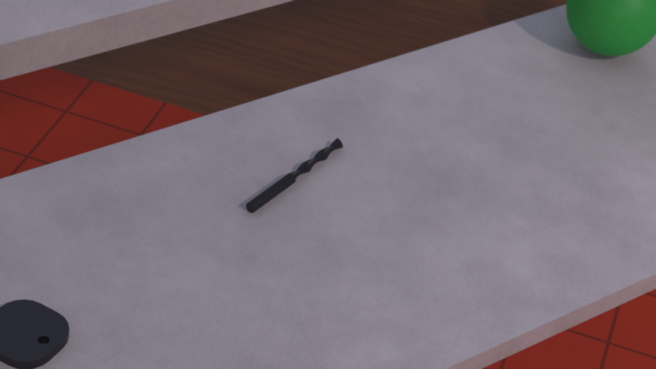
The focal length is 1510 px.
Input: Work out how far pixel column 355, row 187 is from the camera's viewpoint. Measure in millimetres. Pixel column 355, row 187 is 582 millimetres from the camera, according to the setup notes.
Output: 582 millimetres
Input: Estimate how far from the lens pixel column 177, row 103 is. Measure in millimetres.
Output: 626 millimetres
